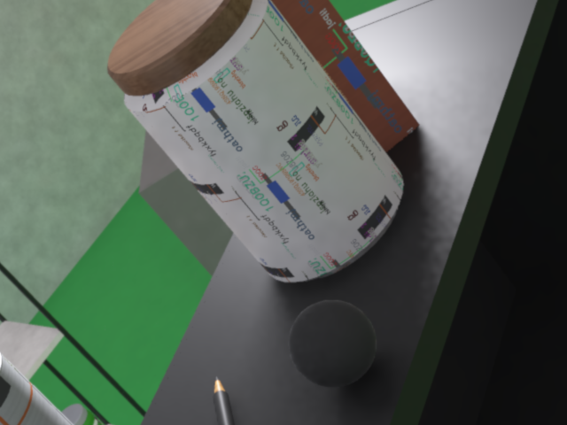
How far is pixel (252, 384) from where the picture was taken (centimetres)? 67.6 cm
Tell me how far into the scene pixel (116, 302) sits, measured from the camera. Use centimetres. 392.1 cm
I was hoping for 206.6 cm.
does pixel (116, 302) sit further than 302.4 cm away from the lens yes
